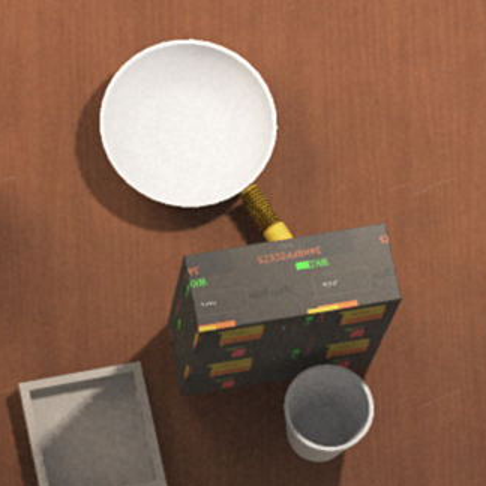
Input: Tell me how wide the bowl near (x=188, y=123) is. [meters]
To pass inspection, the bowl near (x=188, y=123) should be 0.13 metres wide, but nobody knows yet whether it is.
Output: 0.15 metres
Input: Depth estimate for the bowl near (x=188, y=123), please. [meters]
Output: 2.83 metres
